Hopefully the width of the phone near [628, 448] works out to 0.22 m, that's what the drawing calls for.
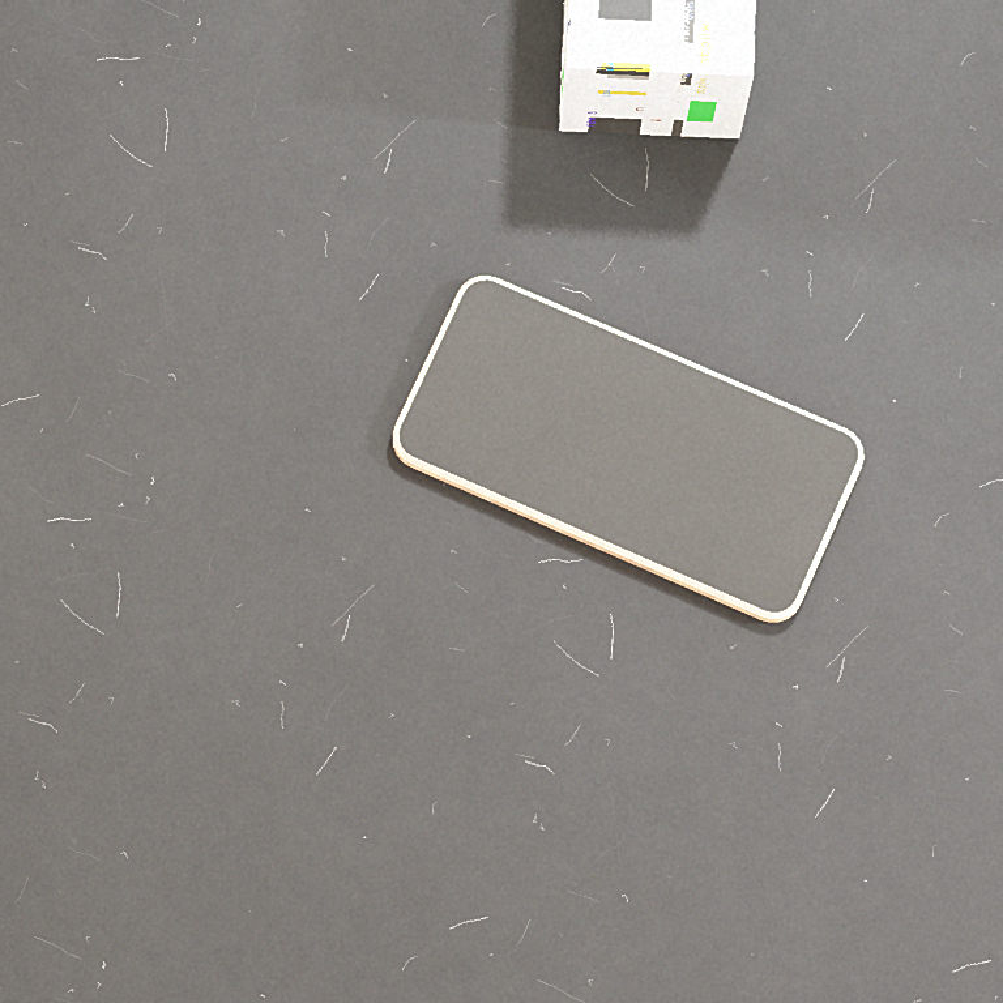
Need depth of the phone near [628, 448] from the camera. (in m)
1.75

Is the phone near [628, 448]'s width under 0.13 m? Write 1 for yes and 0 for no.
1

